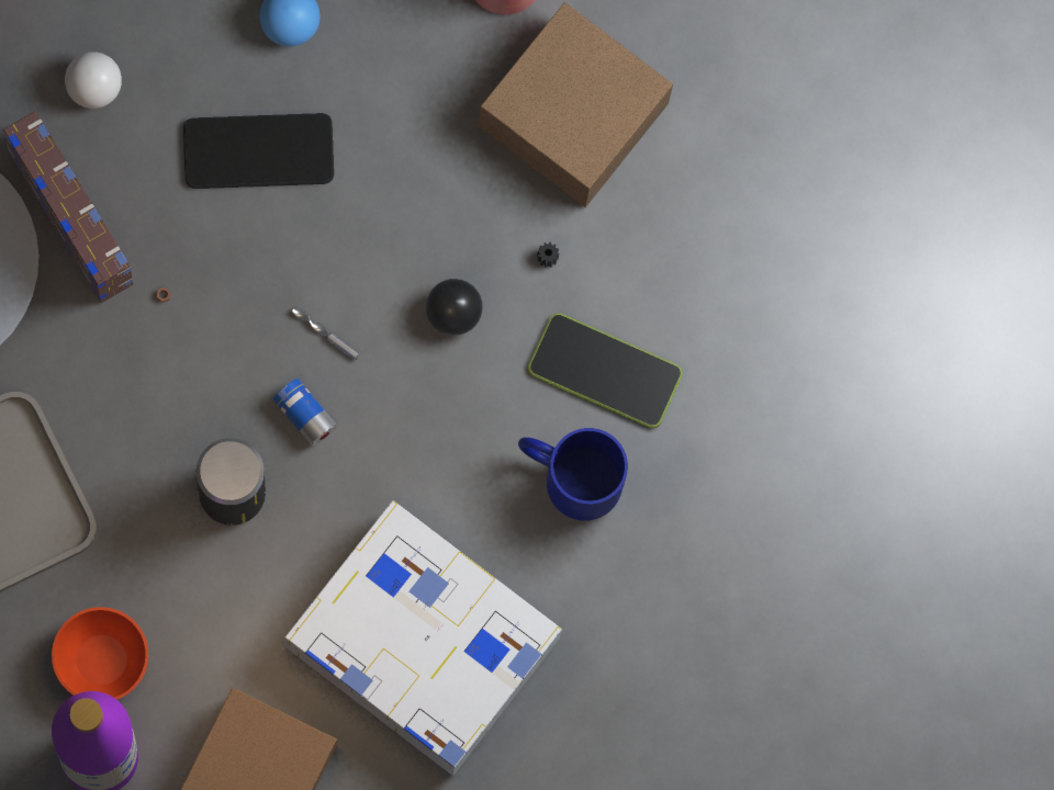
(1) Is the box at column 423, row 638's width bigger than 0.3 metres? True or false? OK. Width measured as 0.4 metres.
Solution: true
